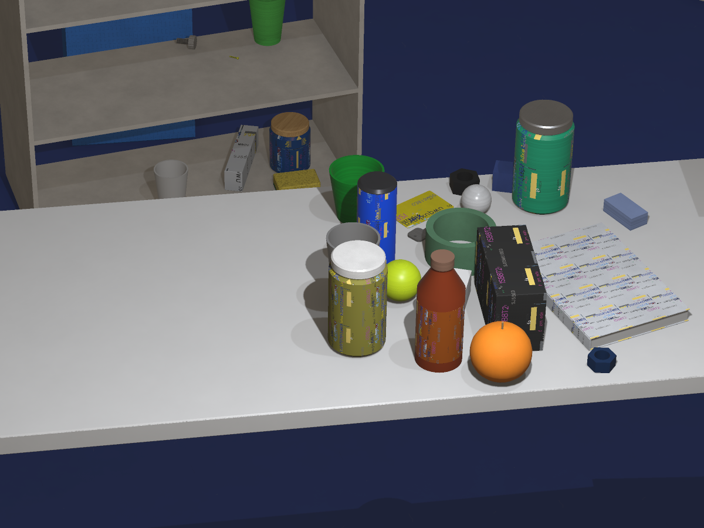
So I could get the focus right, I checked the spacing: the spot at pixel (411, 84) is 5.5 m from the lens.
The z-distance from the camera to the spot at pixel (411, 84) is 5.5 m.
